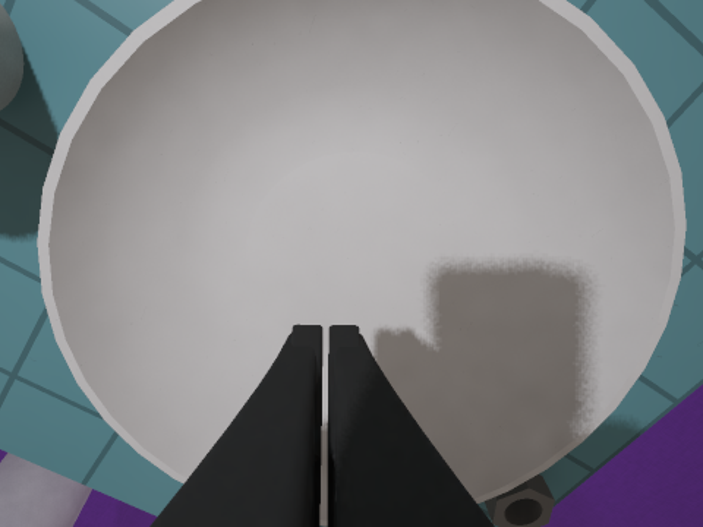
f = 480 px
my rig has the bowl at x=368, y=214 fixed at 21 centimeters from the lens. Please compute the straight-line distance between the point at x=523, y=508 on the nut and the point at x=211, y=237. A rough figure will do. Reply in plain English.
I get 23 centimeters.
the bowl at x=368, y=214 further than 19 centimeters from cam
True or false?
true
